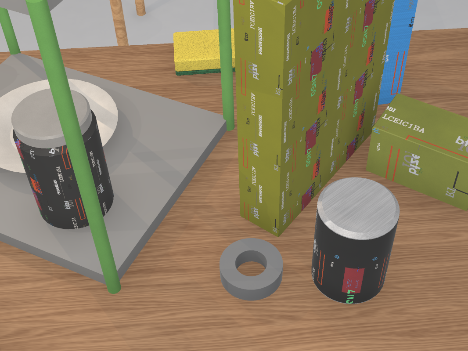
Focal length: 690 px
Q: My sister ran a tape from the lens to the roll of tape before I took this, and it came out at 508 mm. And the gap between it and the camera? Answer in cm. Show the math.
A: Distance from the camera = 50.8 cm (as stated)
Answer: 50.8 cm
